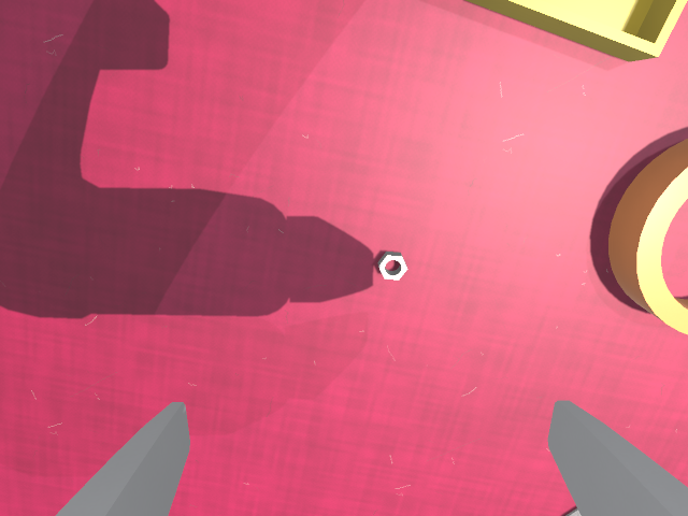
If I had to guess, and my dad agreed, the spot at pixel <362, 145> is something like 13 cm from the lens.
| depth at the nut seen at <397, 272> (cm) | 23 |
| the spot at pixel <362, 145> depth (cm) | 21.4 |
